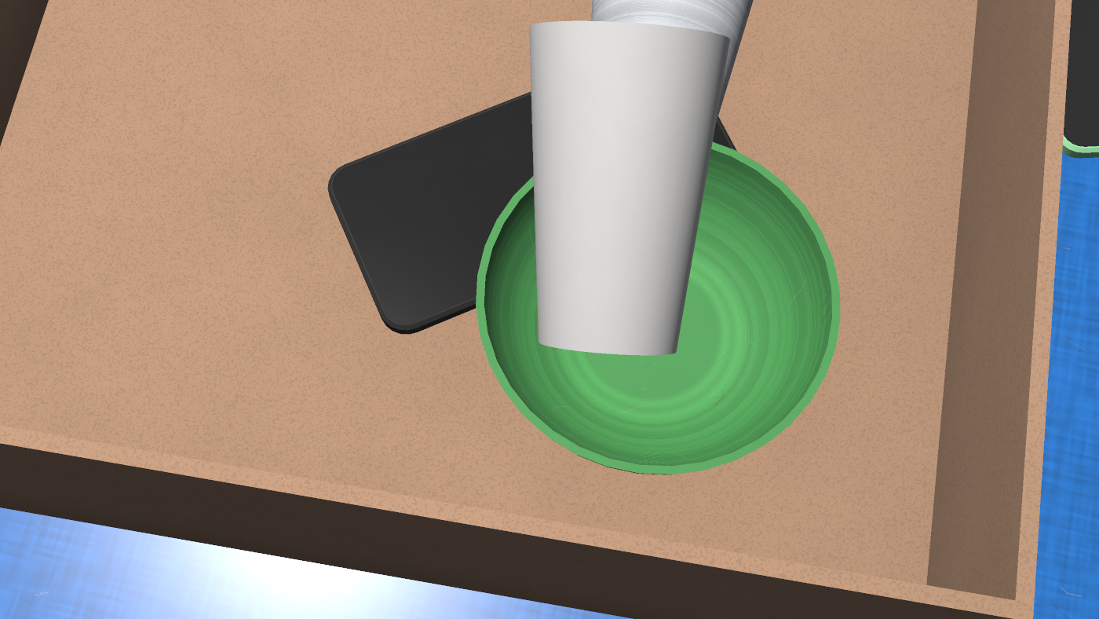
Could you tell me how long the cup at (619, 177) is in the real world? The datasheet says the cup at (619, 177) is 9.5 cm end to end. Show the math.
Physical size ≈ 9.5 cm (given)
No estimate is needed, so the answer is 9.5 cm.
